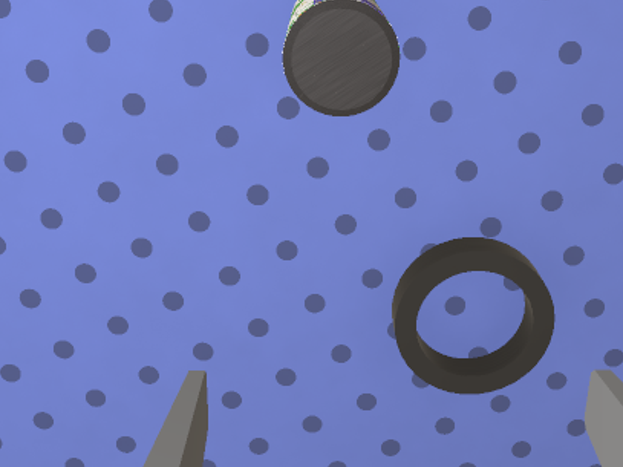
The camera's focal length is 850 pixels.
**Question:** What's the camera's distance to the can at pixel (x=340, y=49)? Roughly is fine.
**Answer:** 0.38 meters

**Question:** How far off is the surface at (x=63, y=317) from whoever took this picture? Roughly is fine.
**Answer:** 0.57 meters

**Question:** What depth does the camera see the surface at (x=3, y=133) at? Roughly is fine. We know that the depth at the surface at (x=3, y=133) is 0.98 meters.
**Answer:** 0.98 meters

